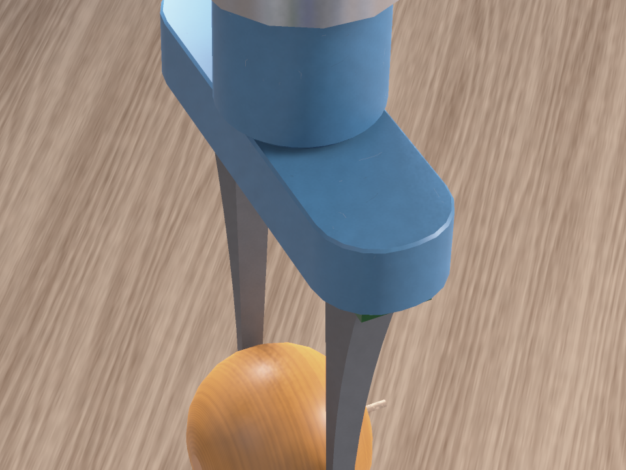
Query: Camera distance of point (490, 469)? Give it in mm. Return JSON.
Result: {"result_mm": 1871}
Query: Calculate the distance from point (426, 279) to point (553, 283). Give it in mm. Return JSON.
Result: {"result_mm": 1430}
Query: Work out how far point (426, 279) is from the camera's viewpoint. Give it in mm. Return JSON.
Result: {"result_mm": 627}
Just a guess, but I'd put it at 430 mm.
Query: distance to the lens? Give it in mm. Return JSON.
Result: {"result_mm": 627}
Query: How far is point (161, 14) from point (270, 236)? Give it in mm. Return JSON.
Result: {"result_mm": 1400}
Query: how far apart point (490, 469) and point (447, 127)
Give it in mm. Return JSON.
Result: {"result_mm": 458}
